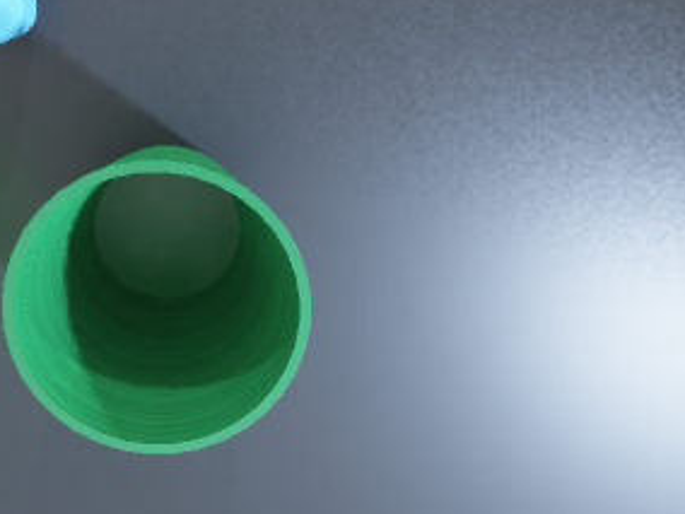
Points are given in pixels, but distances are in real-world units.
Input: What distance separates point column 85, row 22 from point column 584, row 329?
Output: I get 215 millimeters.
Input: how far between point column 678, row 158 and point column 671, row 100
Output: Approximately 21 millimeters.
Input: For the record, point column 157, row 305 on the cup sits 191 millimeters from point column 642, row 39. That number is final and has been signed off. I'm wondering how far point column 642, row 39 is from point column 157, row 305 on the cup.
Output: No need to estimate: it's 191 millimeters.
